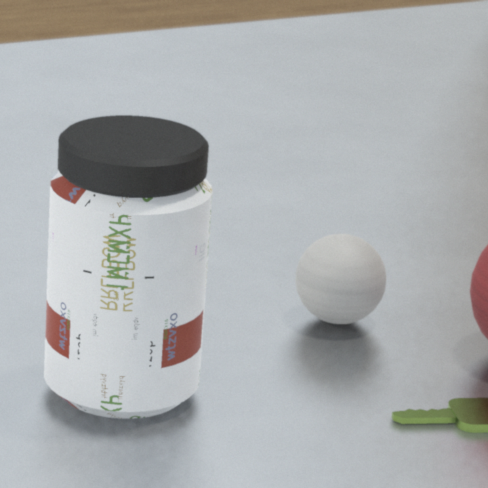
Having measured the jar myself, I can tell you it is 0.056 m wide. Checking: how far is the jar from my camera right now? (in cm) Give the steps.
Actual size ≈ 5.6 cm (your figure)
Edge pixels: (47, 264), (206, 269)
Size in pixels = √((206 − 47)² + (269 − 264)²) = 159 px
Focal length ≈ 1810 px
Depth = focal length × actual size / size in pixels = 1810 × 5.6 / 159 = 63.7 cm
